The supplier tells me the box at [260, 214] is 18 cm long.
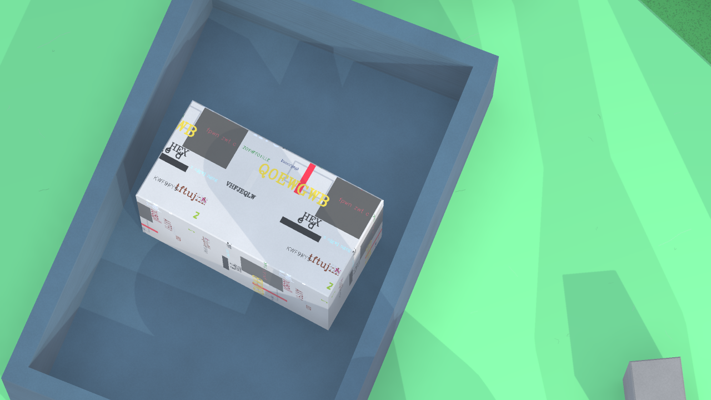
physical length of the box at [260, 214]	18 cm
